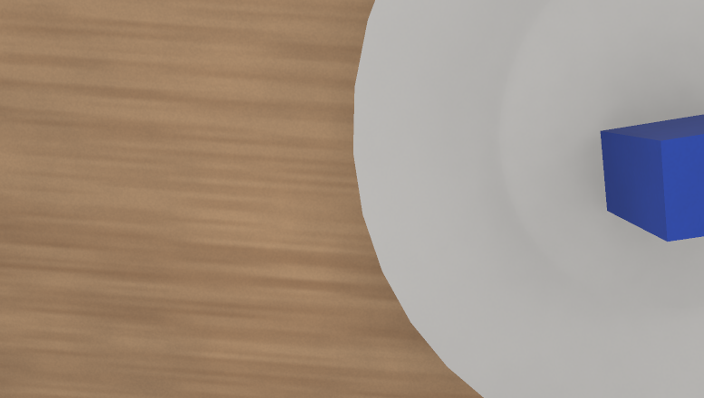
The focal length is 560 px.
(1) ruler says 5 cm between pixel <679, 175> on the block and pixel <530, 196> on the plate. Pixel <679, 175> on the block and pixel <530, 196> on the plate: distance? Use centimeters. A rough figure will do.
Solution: 5 cm
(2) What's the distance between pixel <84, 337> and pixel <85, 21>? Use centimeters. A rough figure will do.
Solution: approx. 11 cm
